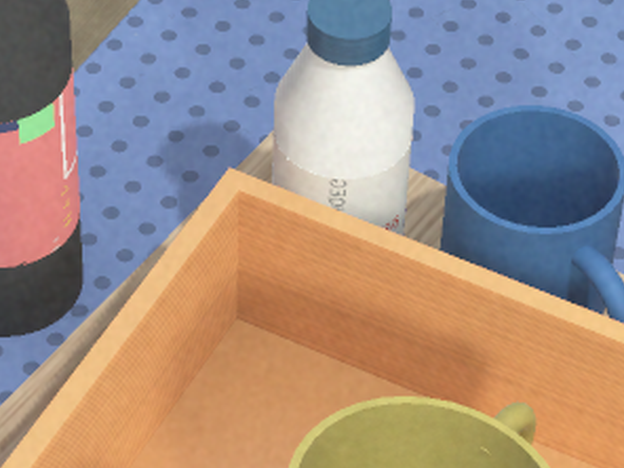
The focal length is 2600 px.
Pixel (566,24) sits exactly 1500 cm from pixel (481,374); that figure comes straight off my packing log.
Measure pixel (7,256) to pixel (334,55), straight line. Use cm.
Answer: 15.1 cm
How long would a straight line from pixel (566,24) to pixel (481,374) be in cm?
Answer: Roughly 23.1 cm. The 1500 cm figure must have the wrong number or unit.
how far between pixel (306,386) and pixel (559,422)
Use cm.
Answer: 9.9 cm
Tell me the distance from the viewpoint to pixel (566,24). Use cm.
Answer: 113.7 cm
